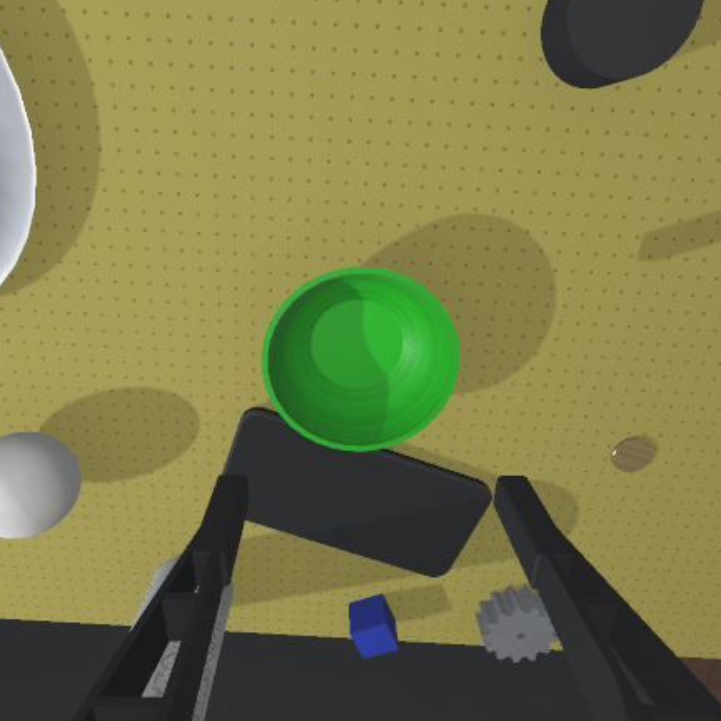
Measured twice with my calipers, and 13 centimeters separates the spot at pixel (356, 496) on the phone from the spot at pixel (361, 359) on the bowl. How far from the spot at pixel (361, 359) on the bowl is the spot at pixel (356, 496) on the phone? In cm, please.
13 centimeters.
